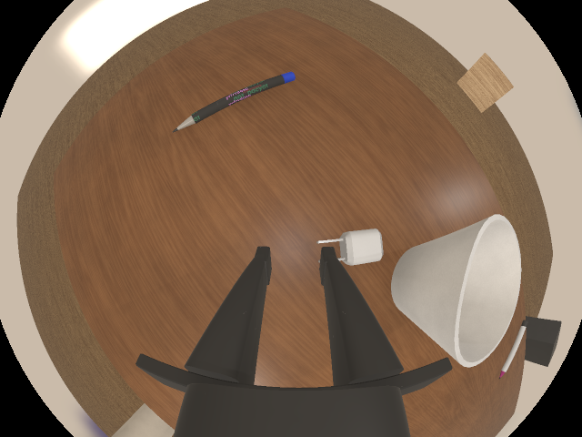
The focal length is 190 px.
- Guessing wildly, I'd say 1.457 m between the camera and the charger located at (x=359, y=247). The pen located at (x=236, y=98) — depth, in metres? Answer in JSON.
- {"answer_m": 0.144}
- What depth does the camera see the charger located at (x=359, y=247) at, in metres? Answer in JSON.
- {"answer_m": 0.114}
